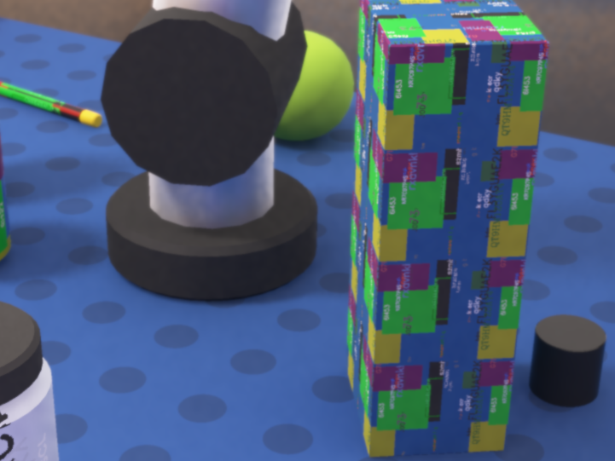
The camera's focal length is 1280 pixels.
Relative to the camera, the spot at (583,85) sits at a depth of 123.3 centimeters.
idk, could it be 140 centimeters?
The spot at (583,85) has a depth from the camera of 123.3 centimeters.
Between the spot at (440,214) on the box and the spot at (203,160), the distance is 18.7 centimeters.
